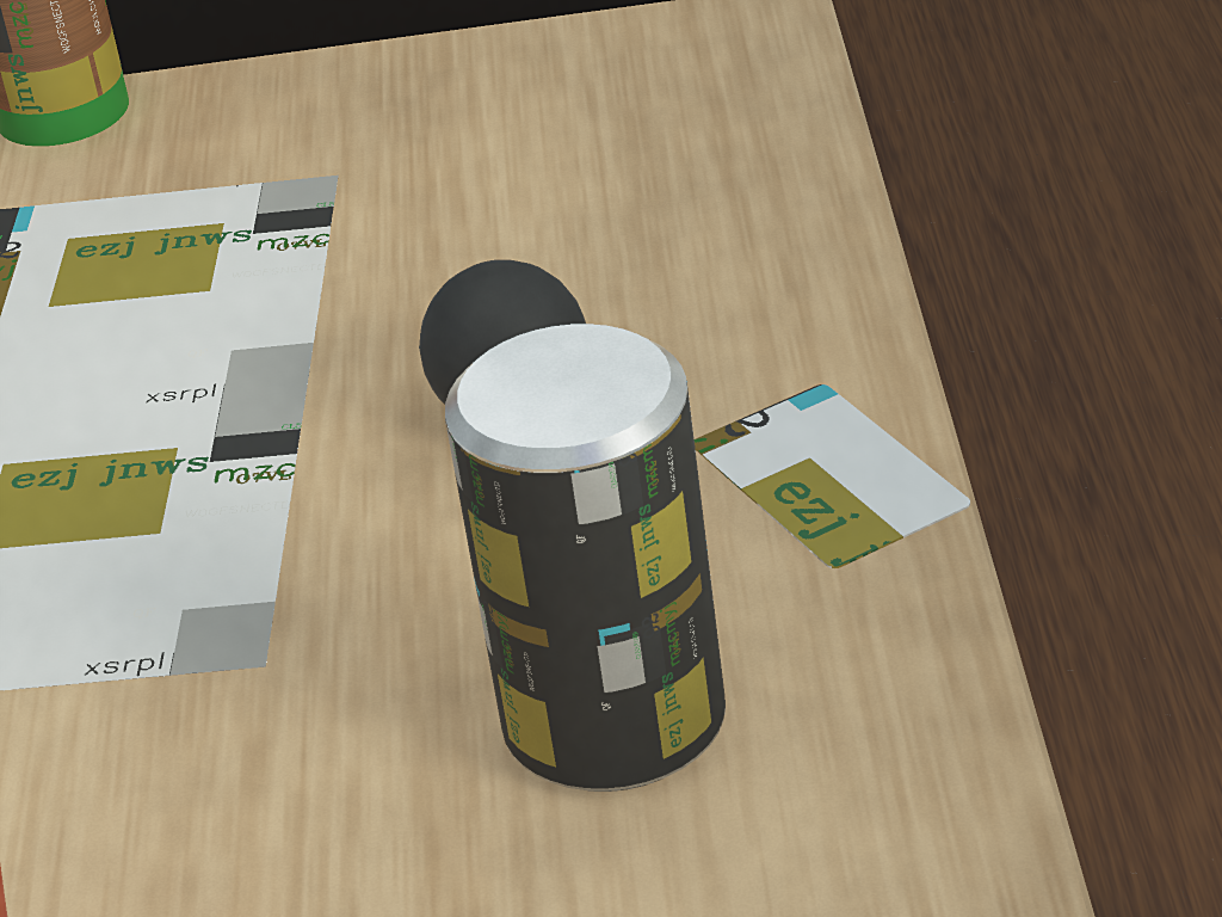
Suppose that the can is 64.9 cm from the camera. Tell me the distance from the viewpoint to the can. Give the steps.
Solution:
Distance ≈ 64.9 cm (as stated)
So the depth is 64.9 cm.
